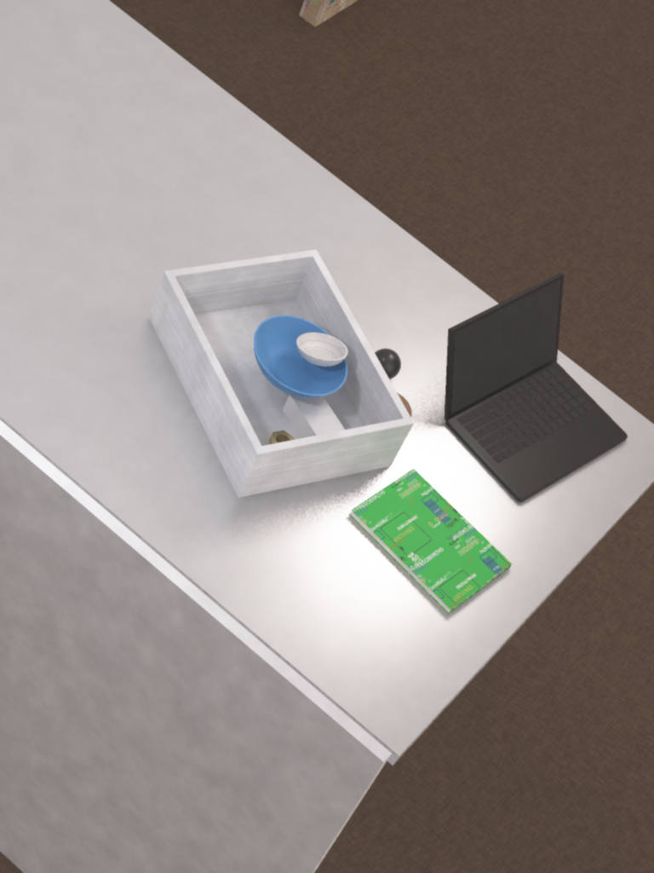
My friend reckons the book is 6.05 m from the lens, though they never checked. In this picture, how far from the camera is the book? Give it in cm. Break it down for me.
True size ≈ 24.1 cm
Edge pixels: (381, 489), (480, 589)
Size in the image = √((480 - 381)² + (589 - 489)²) = 141 px
Focal length ≈ 1960 px
Distance = focal length × true size / size in the image = 1960 × 24.1 / 141 = 335.0 cm
